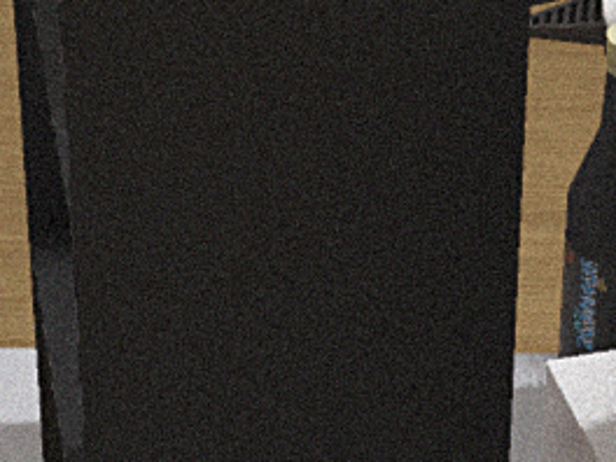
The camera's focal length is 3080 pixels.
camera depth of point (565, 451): 147.5 centimeters.
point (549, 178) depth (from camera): 331.7 centimeters.
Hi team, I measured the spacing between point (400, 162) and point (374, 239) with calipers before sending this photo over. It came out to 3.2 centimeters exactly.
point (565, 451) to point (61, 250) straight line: 27.6 centimeters.
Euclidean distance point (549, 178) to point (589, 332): 180.2 centimeters.
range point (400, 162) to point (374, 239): 3.2 centimeters.
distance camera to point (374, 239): 106.4 centimeters.
